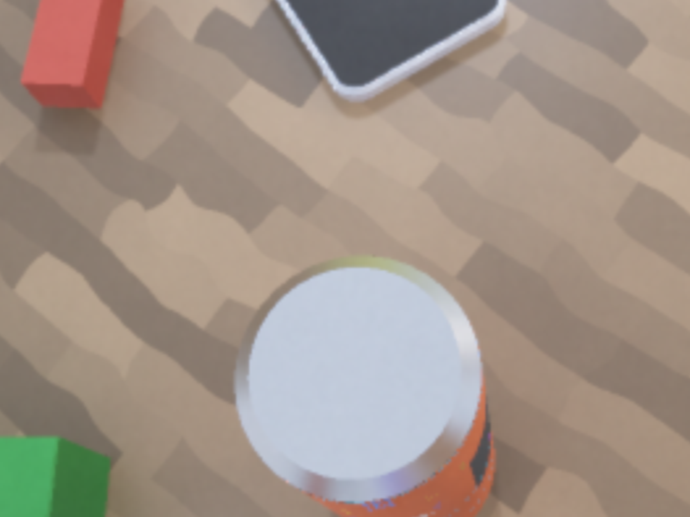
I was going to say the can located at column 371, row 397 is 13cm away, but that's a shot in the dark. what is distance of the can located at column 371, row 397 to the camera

23cm.

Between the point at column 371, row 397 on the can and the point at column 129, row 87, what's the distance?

23cm.

